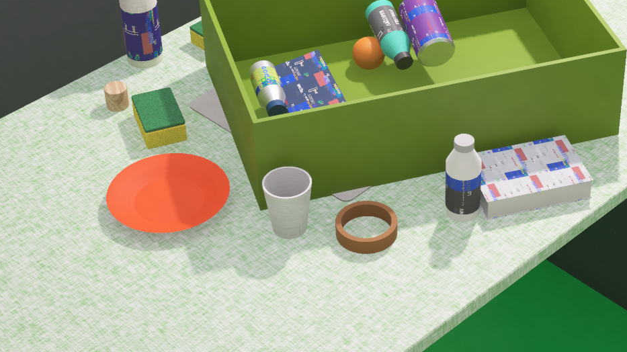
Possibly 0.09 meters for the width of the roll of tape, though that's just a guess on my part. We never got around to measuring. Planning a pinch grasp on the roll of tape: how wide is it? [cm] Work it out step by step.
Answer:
Depth: about 229.2 cm
Edges: (335, 227), (396, 227)
Size in pixels = 396 - 335 = 61 px
Focal length: about 1540 px
Physical size = depth * size in pixels / focal length = 229.2 * 61 / 1540 = 9.1 cm
